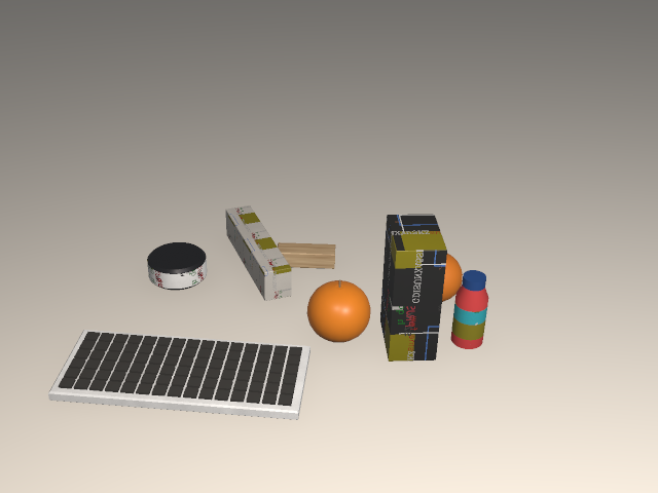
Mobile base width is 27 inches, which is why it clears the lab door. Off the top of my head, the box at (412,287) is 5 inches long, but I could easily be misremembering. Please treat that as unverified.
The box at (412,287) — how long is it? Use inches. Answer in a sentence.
Along its longest axis, the box at (412,287) measures 7 inches.
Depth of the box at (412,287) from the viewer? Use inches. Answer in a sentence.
In camera coordinates, the box at (412,287) has a depth of 43 inches.
